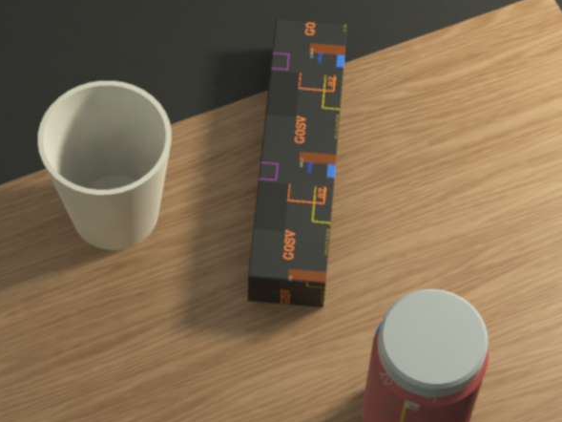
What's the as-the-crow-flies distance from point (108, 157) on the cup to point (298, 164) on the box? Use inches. 4.7 inches
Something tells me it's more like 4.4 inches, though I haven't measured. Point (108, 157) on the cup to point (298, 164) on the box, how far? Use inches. 4.7 inches or so.
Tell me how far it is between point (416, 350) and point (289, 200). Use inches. About 6.6 inches, straight-line.
